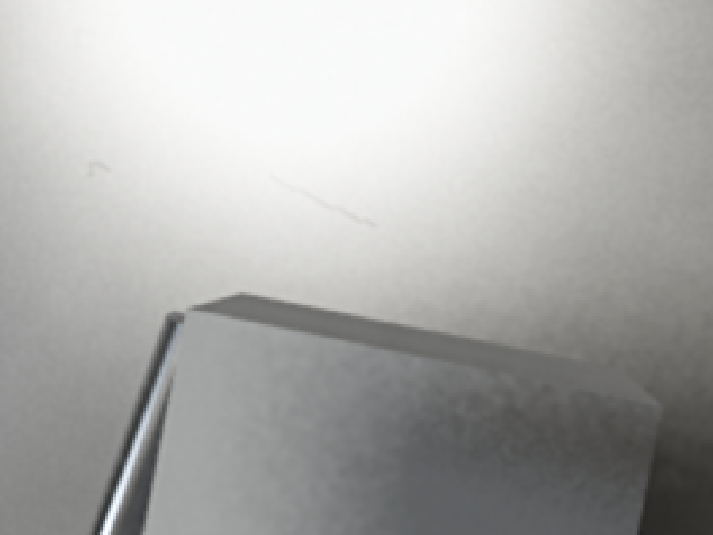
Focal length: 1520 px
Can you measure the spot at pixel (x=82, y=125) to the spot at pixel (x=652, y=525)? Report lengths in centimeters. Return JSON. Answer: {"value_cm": 8.4}
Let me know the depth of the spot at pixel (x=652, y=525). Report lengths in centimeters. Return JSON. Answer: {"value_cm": 18.5}
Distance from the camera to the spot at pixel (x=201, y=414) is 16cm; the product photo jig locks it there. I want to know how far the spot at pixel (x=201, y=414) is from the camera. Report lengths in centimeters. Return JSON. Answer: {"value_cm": 16}
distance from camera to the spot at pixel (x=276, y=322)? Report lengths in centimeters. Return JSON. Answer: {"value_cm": 16.4}
